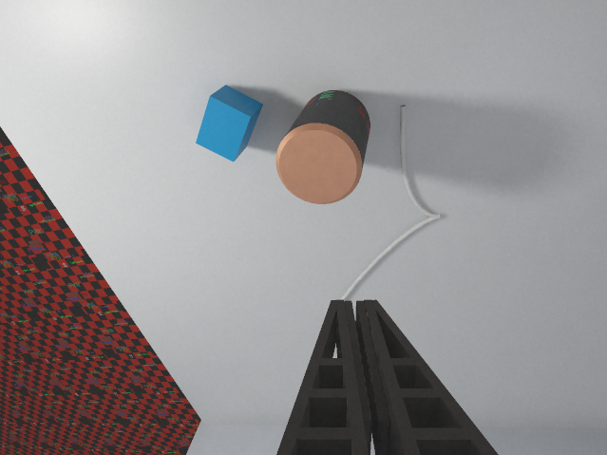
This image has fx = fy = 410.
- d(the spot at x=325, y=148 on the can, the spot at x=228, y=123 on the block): 0.13 m
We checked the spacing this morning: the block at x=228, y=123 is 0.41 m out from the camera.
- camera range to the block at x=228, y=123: 0.41 m
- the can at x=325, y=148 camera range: 0.33 m
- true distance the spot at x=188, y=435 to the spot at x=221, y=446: 1.69 m
